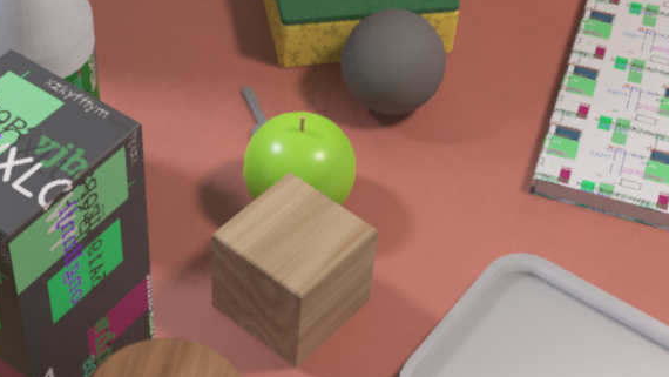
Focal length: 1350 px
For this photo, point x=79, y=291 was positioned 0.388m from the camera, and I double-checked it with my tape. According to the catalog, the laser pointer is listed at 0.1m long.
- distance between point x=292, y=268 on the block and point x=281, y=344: 0.036m
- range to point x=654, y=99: 0.593m
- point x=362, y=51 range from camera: 0.563m
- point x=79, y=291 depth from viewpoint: 0.388m
